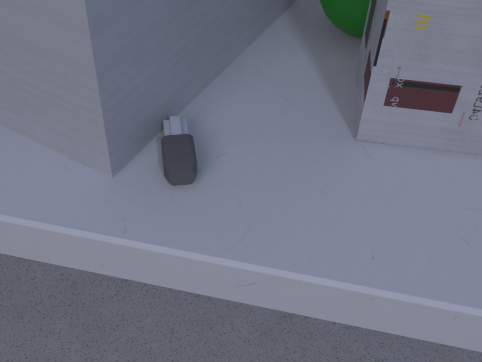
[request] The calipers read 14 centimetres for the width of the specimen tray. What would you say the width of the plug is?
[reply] 1.6 centimetres
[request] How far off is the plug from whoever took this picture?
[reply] 29.3 centimetres
